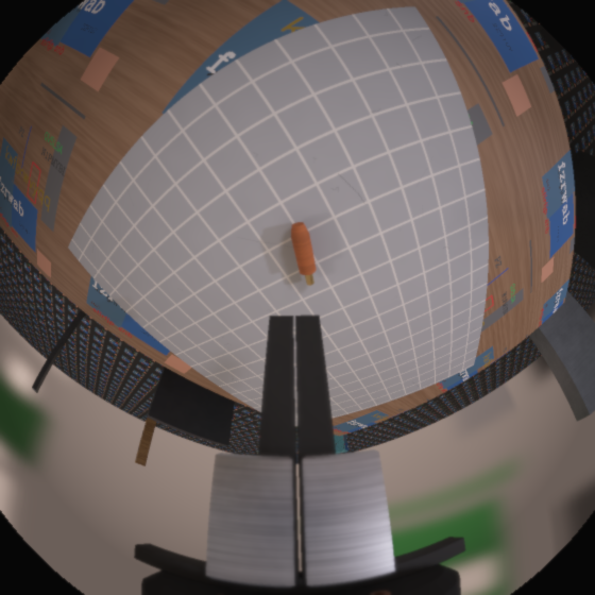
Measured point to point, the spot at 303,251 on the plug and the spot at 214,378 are 19.4 cm apart.
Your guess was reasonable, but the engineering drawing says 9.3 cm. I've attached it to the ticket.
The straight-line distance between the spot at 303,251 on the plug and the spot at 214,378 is 9.3 cm.
